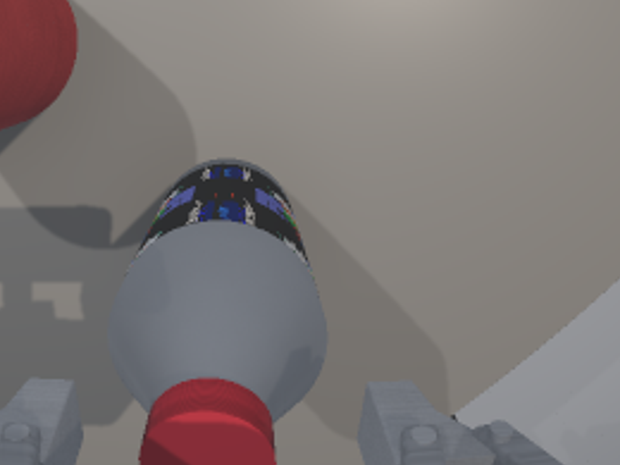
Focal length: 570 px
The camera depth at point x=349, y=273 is 30.1 cm.
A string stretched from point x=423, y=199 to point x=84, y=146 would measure 17.5 cm.
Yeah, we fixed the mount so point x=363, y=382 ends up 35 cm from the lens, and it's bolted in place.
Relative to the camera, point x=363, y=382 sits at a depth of 35 cm.
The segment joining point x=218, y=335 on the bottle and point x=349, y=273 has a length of 18.6 cm.
